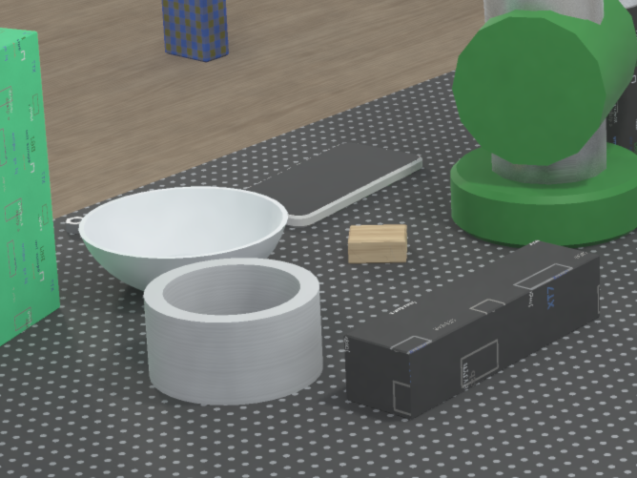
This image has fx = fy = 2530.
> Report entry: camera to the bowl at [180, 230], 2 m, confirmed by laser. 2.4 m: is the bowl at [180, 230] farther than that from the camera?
No
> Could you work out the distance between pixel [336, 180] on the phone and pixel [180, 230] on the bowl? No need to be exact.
0.2 m
